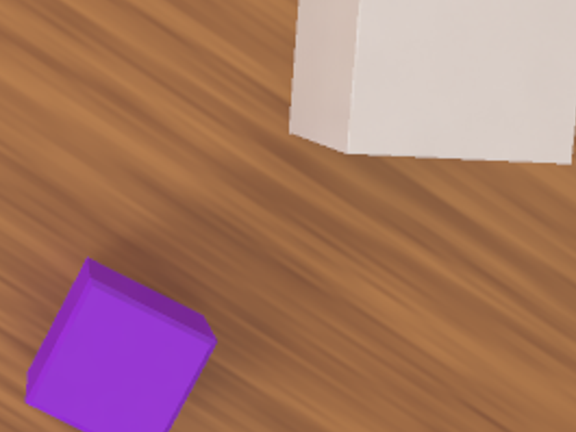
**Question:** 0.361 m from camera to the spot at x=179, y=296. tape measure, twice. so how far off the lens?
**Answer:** You said it's 0.361 m.

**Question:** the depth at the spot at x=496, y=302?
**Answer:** Depth: 0.376 m.

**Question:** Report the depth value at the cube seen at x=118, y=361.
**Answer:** It's 0.325 m away.

